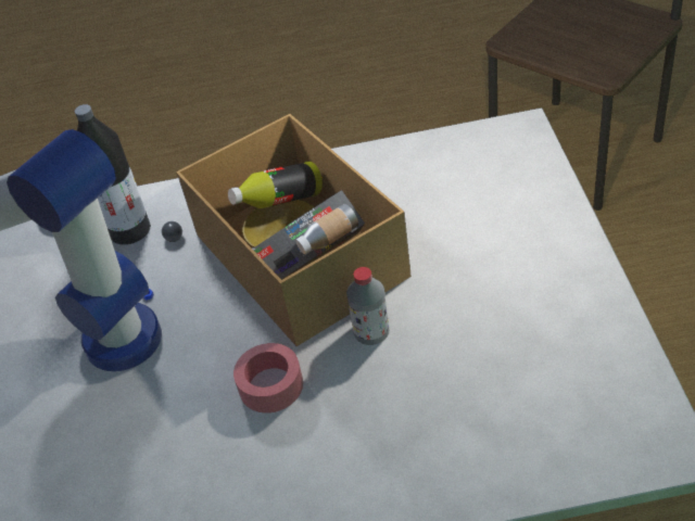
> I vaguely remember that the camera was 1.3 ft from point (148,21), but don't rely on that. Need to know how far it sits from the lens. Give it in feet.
13.2 ft
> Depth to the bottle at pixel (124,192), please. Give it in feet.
6.2 ft
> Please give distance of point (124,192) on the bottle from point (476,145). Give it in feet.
2.4 ft
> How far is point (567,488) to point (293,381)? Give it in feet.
1.6 ft
